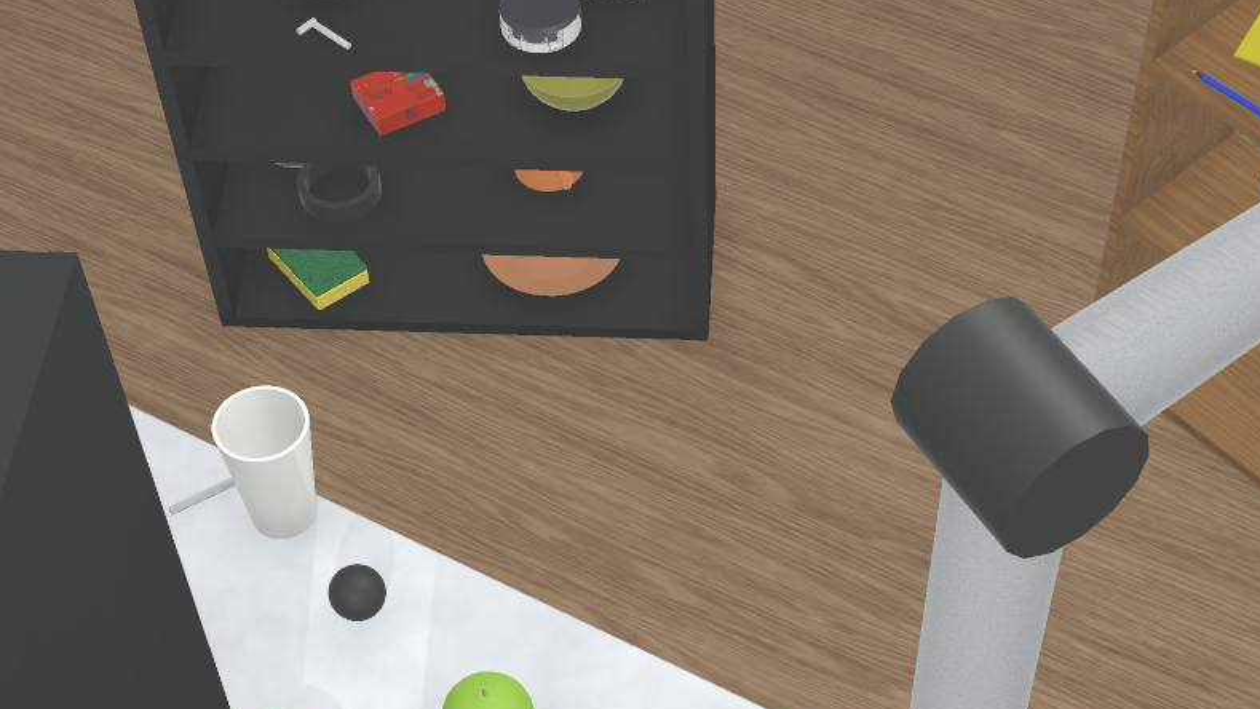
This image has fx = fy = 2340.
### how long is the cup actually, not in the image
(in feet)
0.4 feet

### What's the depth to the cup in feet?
5.7 feet

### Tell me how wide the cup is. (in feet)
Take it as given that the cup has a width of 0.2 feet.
0.2 feet

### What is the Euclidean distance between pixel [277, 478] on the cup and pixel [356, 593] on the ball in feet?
0.3 feet

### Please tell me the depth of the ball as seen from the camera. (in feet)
5.5 feet

